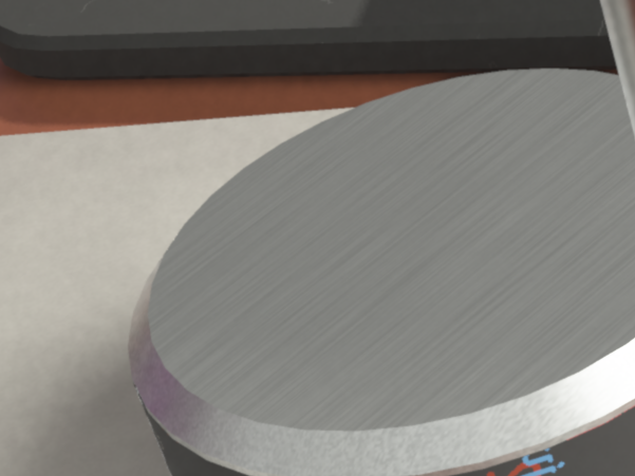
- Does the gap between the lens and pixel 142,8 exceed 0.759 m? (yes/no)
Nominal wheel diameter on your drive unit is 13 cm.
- no
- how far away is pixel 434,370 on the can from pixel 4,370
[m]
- 0.111 m
